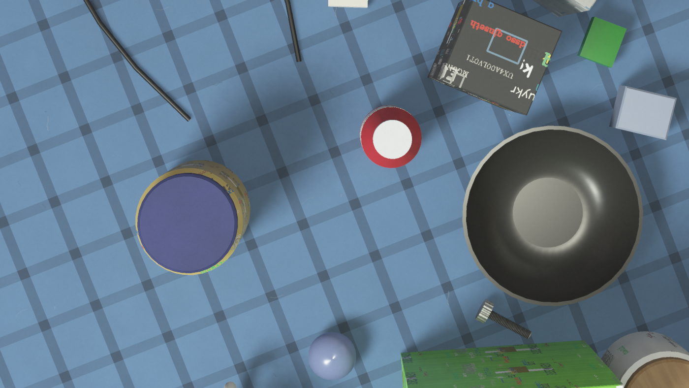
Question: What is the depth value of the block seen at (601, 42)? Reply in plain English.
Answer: Estimated at 1.58 m.

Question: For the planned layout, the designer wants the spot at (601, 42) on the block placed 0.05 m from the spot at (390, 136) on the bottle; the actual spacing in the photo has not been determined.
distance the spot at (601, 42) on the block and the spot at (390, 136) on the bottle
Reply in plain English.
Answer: Approximately 0.21 m.

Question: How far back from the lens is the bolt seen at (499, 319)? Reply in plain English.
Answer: About 1.6 m.

